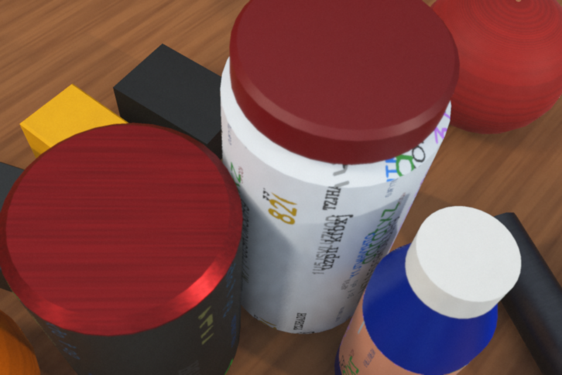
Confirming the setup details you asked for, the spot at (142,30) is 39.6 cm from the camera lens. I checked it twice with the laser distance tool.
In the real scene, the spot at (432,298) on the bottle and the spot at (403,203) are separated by 3.6 cm, point to point.
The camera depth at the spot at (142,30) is 39.6 cm.
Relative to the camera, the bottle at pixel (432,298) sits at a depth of 18.2 cm.
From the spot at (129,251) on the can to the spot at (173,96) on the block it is 16.2 cm.
